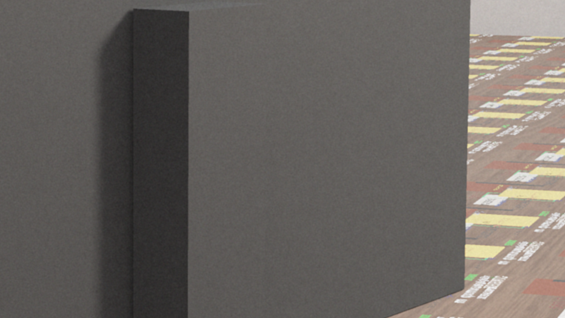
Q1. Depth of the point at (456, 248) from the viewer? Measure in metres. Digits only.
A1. 1.051

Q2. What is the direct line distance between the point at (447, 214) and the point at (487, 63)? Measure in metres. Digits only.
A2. 2.639

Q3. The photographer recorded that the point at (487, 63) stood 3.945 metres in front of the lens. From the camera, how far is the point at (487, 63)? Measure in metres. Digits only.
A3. 3.945

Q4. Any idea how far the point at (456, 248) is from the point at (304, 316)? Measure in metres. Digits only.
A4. 0.159

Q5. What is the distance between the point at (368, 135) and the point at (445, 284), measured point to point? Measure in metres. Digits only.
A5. 0.125

